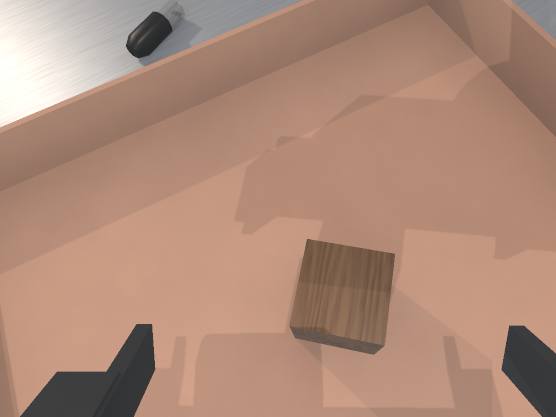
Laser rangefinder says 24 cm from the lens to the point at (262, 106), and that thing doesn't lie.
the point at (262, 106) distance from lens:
24 cm
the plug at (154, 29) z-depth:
26 cm
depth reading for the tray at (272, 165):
22 cm
